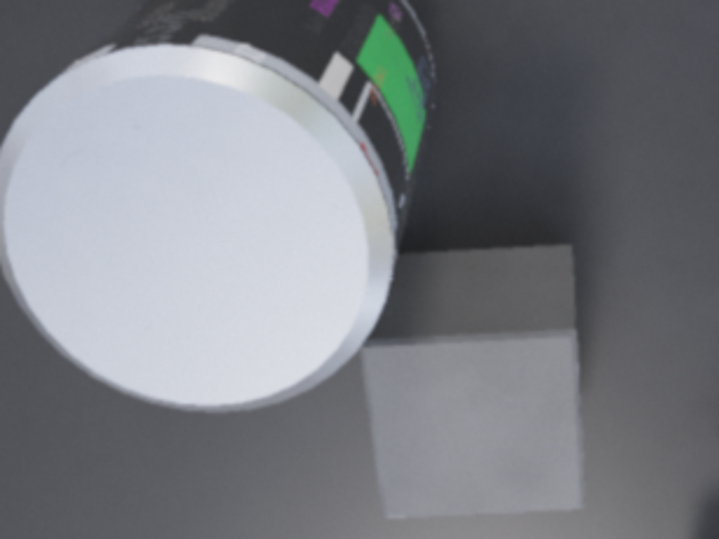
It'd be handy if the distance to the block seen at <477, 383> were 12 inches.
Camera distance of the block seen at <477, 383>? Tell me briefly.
Seen from the camera, the block seen at <477, 383> lies at a depth of 12.2 inches.
